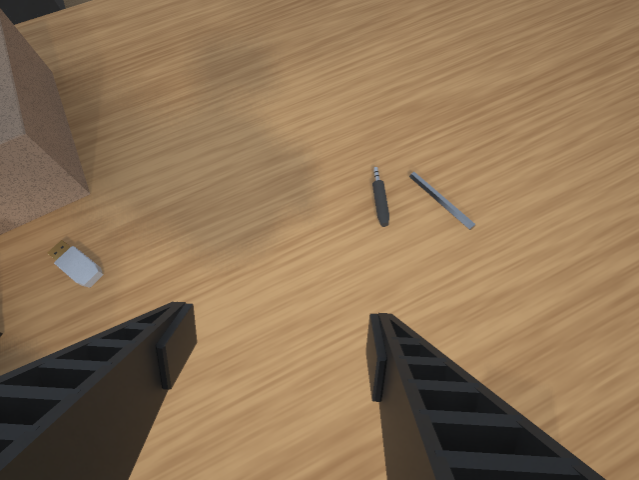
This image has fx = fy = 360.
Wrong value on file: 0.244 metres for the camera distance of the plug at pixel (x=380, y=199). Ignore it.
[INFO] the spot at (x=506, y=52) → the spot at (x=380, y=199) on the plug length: 0.197 metres
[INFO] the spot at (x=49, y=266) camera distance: 0.243 metres
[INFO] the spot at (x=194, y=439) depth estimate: 0.188 metres
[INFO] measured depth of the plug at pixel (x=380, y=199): 0.241 metres
